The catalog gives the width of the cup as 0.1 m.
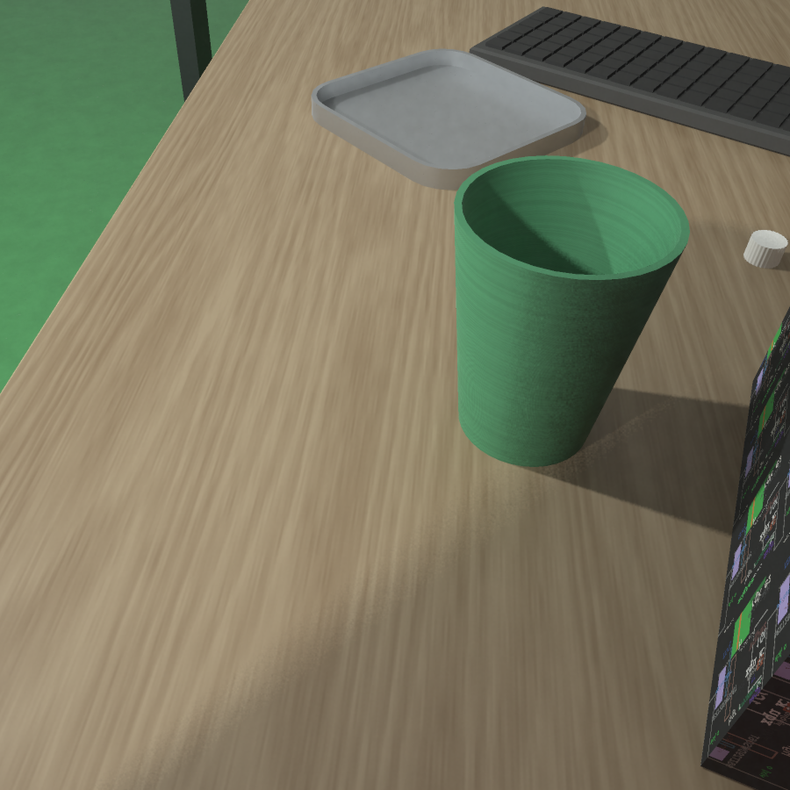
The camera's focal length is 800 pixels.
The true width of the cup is 0.1 m.
